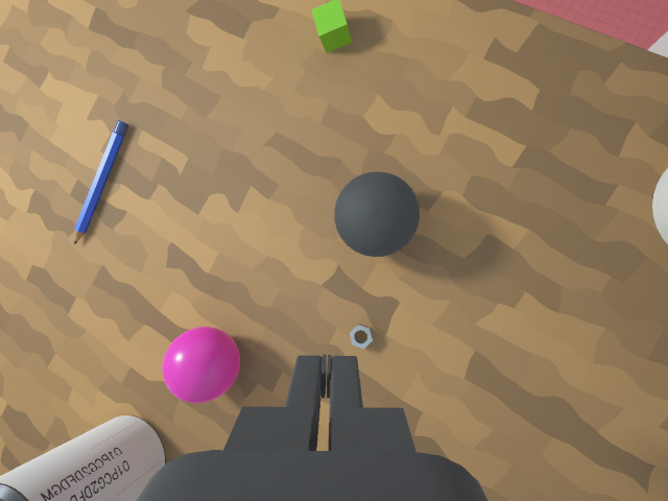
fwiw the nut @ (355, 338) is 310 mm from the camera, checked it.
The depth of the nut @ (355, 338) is 310 mm.
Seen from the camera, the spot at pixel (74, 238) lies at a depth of 381 mm.
